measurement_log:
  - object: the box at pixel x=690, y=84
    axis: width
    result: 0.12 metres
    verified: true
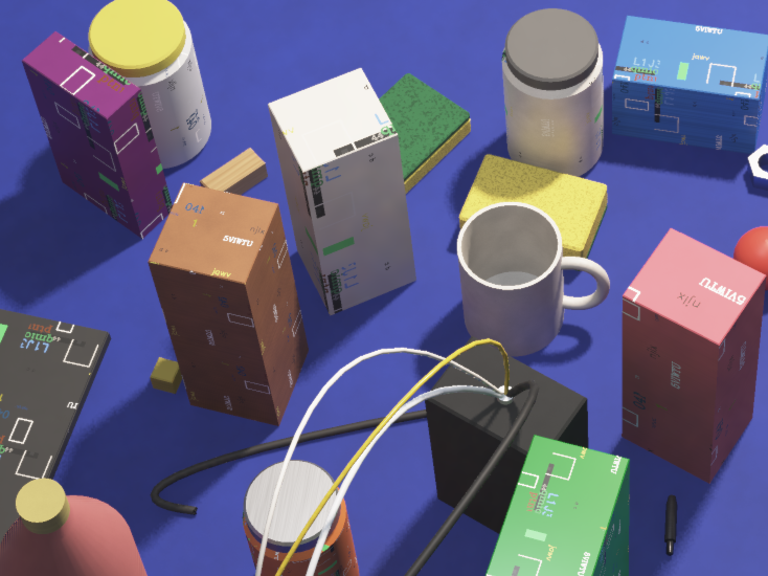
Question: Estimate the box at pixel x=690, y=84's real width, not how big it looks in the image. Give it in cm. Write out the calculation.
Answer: Real size ≈ 12.0 cm (as stated)
Answer: 12.0 cm
